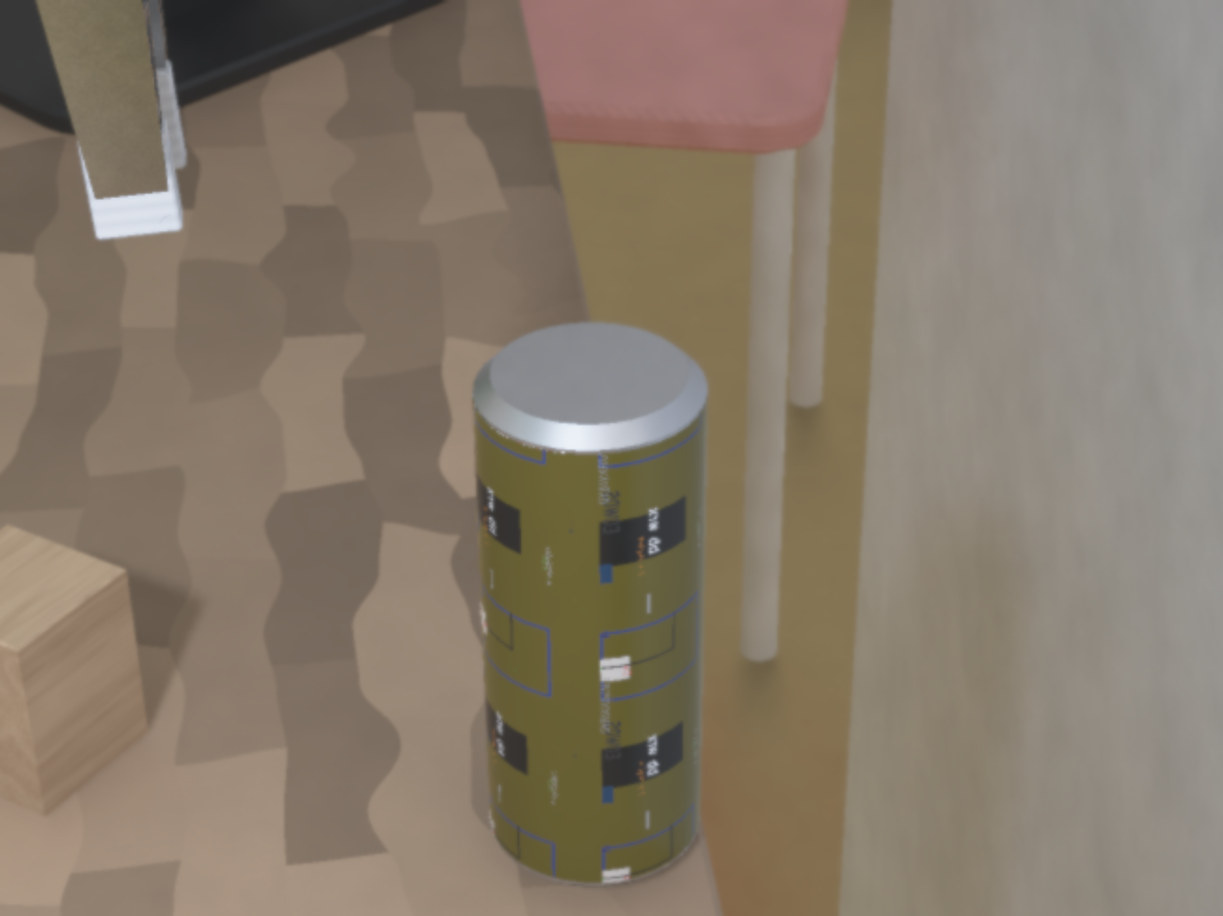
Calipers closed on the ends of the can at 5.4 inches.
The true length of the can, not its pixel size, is 5.4 inches.
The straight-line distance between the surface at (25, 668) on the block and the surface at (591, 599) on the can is 5.8 inches.
